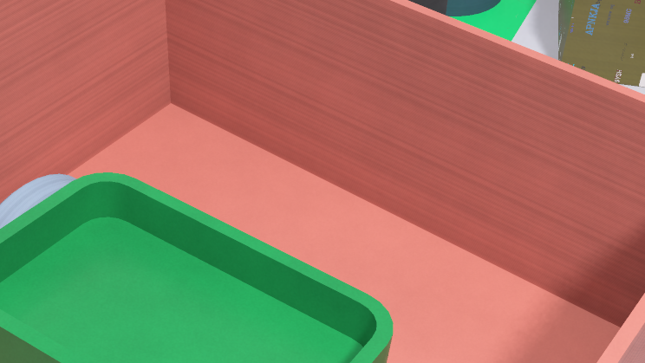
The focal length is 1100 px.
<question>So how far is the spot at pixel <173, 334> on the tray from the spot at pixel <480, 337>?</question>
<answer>6.6 in.</answer>
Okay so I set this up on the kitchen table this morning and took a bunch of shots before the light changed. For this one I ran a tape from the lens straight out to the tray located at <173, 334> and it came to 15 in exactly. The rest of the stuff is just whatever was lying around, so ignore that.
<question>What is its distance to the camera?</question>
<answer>15 in.</answer>
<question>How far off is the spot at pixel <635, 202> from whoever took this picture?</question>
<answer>18.3 in.</answer>
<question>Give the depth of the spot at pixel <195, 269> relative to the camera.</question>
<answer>16.1 in.</answer>
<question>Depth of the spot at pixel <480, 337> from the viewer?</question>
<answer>19.7 in.</answer>
